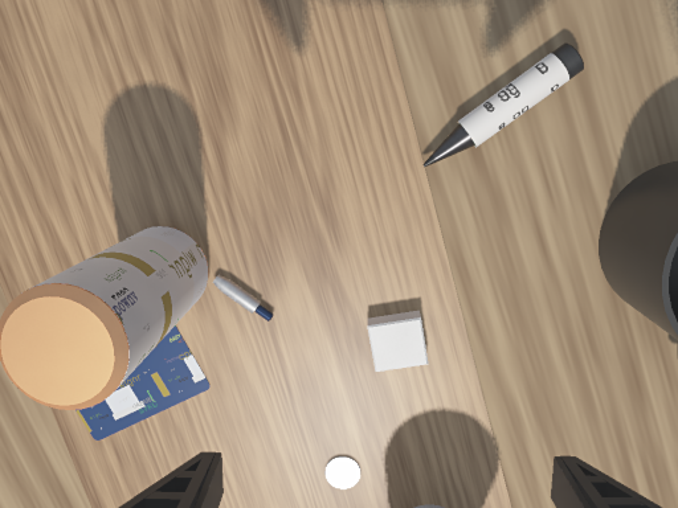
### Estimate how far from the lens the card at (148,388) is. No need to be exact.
approximately 39 cm

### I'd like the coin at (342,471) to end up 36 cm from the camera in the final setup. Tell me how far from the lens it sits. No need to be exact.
approximately 40 cm

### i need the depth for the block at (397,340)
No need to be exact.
approximately 36 cm

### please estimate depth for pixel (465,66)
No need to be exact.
approximately 34 cm

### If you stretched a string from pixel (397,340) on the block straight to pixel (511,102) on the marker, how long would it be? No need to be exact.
approximately 14 cm

